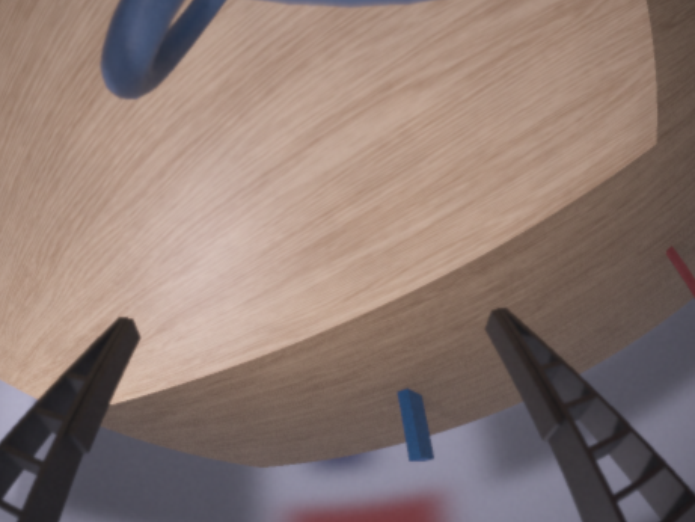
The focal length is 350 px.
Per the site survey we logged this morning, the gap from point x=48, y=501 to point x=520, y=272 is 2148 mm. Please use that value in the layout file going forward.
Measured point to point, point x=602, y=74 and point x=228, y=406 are 3545 mm apart.
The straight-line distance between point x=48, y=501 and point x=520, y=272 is 2148 mm.
